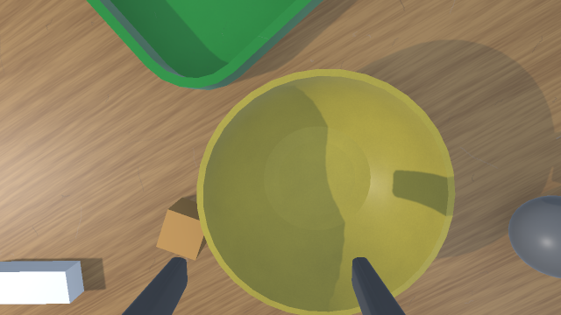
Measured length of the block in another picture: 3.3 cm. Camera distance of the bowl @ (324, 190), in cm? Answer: ~19 cm
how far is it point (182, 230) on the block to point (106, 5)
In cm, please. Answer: ~12.4 cm
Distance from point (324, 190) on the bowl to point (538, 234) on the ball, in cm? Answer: ~10.9 cm
